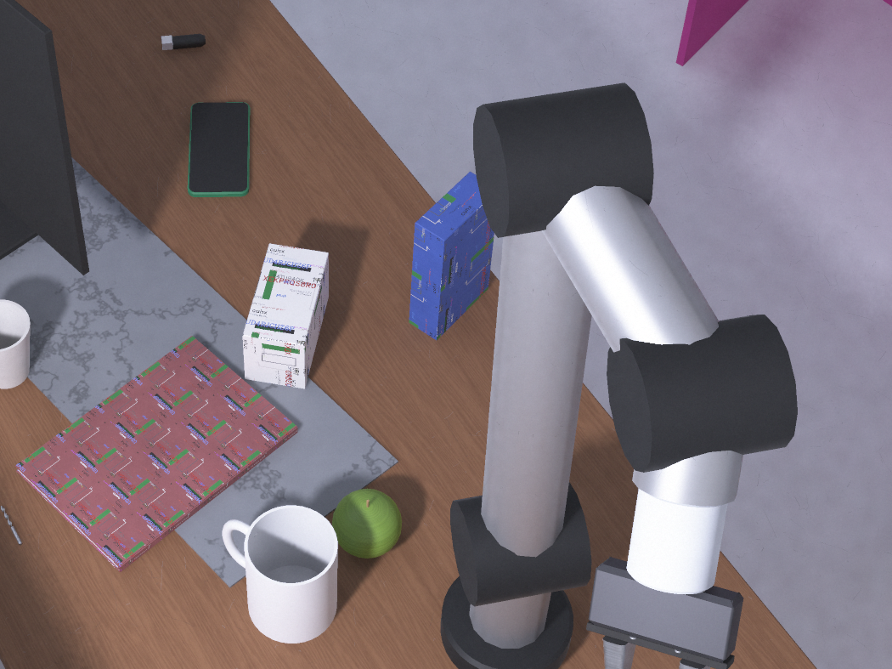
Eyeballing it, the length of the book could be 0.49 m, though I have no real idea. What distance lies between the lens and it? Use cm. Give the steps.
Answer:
Physical span ~ 24.0 cm
Opposite edges: (66, 519), (243, 380)
Span in the image = sqrt((243 - 66)**2 + (519 - 380)**2) = 225 px
Focal length ~ 1860 px
Distance = focal length * physical span / span in the image = 1860 * 24.0 / 225 = 198.4 cm
